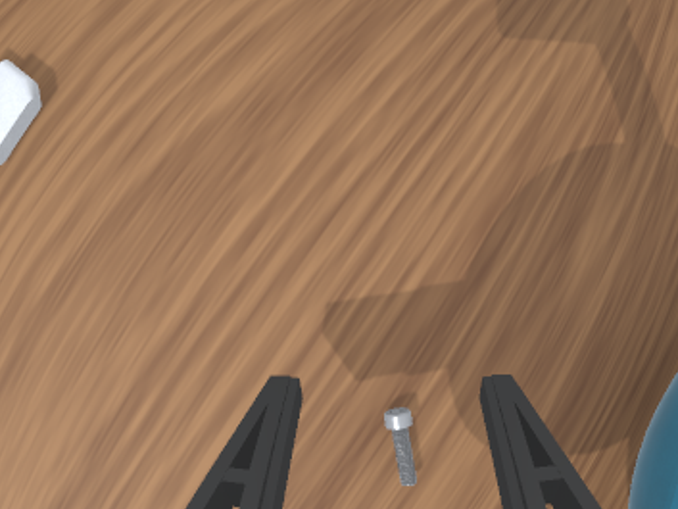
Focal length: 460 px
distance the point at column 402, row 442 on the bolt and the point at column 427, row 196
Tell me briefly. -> Roughly 73 millimeters in a straight line.
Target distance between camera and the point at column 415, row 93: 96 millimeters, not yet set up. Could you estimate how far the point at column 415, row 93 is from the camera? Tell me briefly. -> Roughly 139 millimeters.
